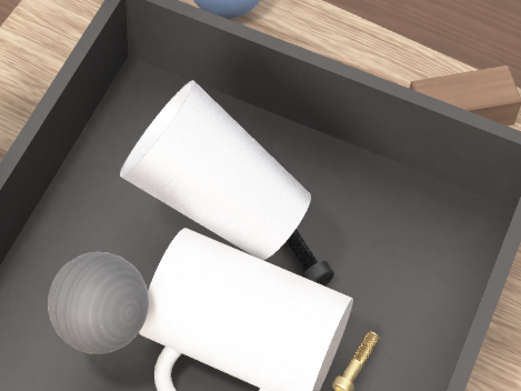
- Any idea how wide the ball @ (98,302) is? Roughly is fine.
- About 2 in across.
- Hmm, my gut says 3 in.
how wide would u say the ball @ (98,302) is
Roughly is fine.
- Something like 2 in.
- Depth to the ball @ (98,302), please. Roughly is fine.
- Approximately 31 in.
